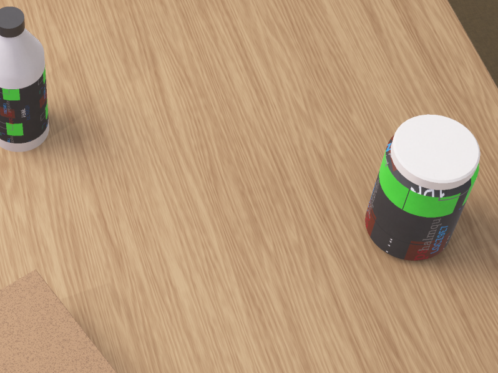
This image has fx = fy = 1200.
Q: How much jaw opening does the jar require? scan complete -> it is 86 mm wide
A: 86 mm
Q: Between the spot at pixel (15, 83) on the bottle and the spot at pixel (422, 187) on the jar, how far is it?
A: Approximately 414 mm
